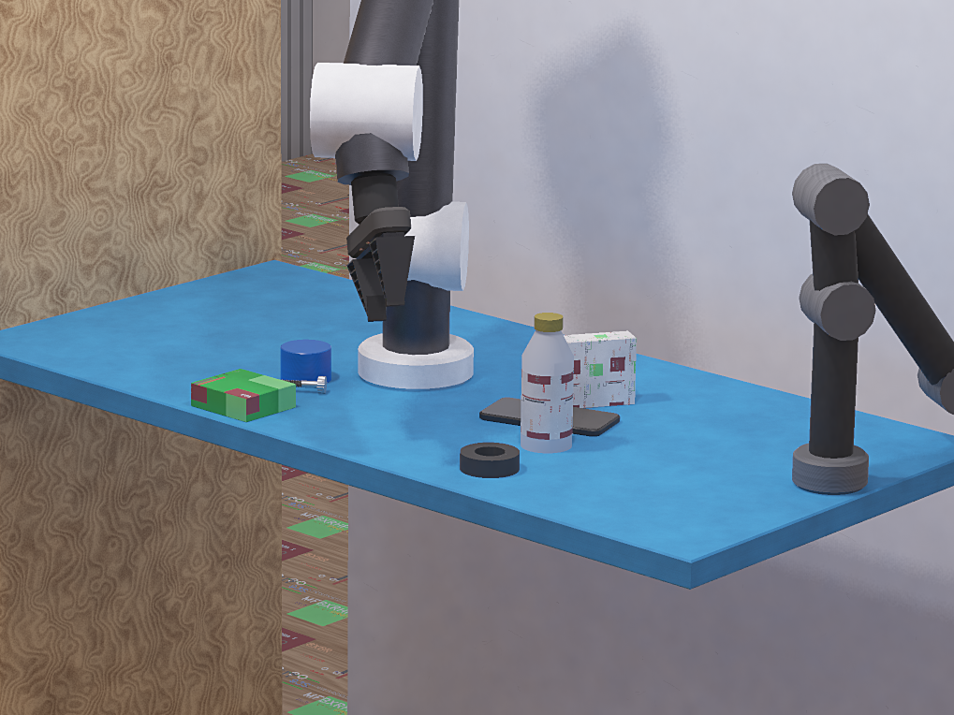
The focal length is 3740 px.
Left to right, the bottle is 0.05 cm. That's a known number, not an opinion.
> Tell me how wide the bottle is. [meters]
Roughly 0.05 metres. The 0.05 cm figure must have the wrong number or unit.
